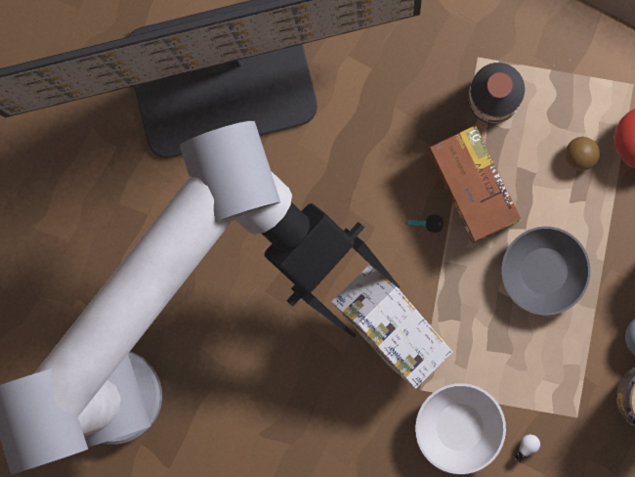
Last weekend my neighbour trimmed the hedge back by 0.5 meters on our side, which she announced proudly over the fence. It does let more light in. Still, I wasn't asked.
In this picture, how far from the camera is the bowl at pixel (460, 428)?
2.63 meters
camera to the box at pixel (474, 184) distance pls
2.57 meters
